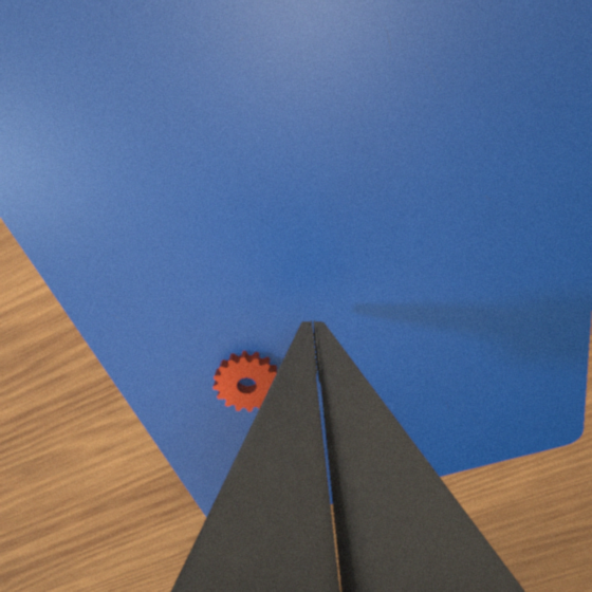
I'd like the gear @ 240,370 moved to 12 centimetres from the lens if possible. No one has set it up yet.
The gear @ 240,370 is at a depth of 18.5 centimetres.
